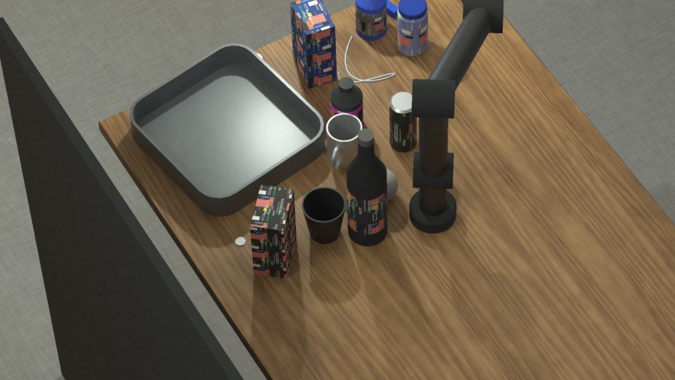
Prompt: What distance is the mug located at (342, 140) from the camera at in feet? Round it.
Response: around 17 ft

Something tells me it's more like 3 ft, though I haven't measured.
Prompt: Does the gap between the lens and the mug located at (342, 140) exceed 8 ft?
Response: yes

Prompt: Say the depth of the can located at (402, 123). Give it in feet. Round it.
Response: around 17 ft

